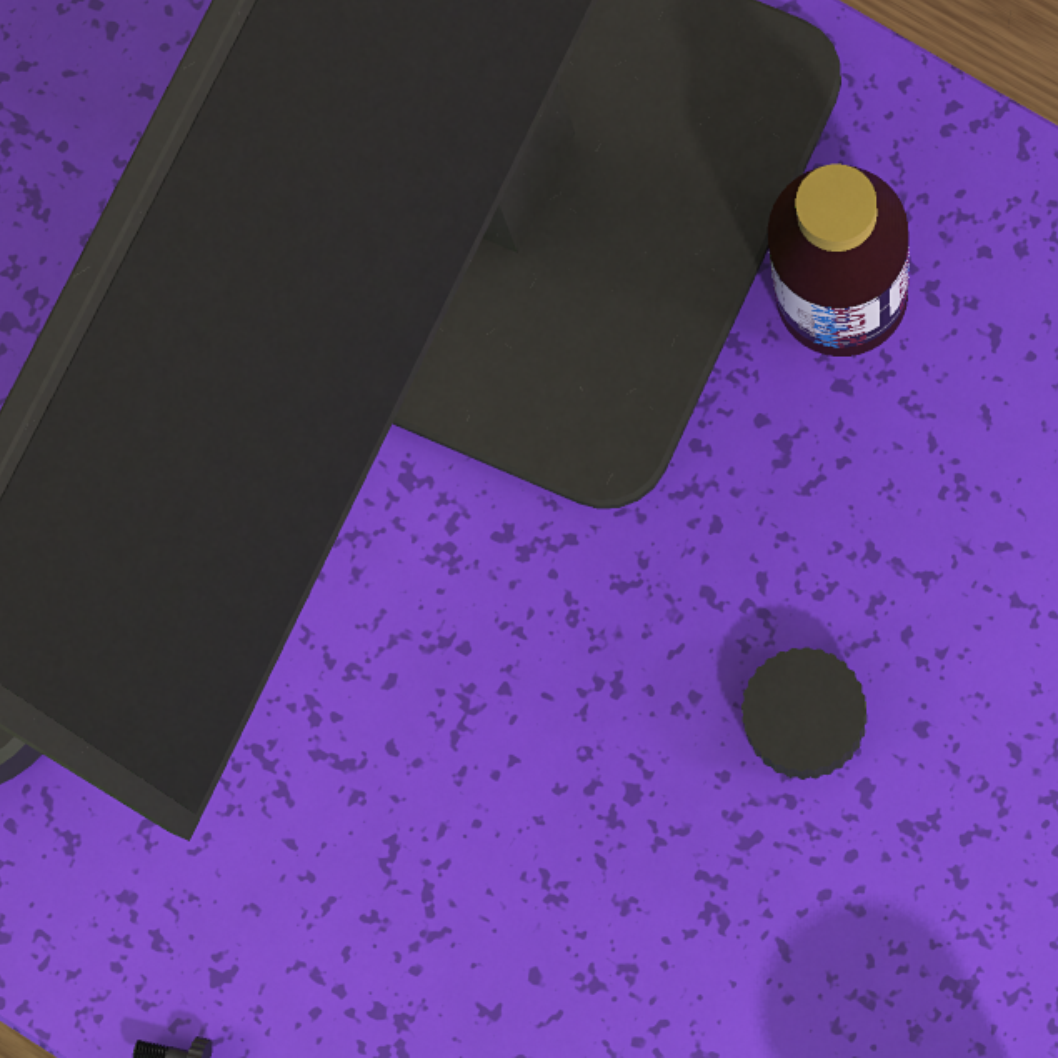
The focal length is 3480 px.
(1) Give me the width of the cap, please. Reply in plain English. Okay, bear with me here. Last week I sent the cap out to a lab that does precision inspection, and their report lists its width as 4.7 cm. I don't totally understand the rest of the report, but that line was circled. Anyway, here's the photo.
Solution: 4.7 cm wide.
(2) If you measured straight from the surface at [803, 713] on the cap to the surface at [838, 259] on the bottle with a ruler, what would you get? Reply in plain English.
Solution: It comes to 17.9 cm.
